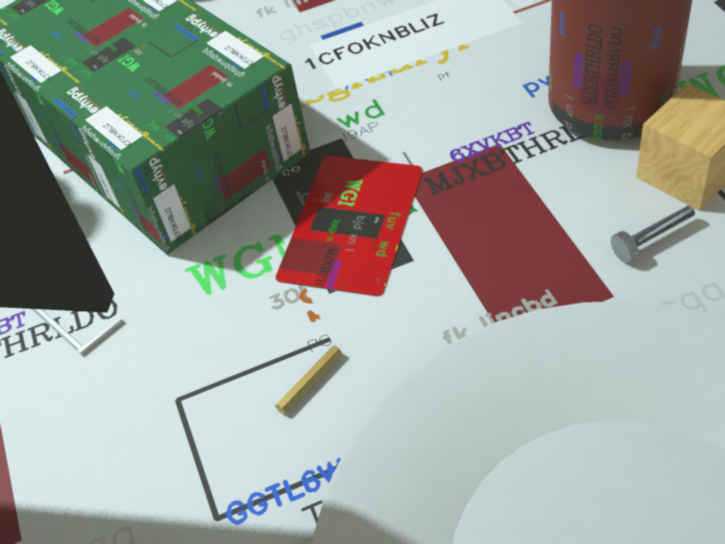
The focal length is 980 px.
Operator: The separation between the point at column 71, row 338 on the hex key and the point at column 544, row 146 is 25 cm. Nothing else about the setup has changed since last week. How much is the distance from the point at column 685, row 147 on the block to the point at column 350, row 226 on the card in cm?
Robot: The direct distance between the point at column 685, row 147 on the block and the point at column 350, row 226 on the card works out to 15.9 cm.
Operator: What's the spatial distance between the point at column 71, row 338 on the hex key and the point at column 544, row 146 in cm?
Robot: A straight line from the point at column 71, row 338 on the hex key to the point at column 544, row 146 would be 25 cm long.
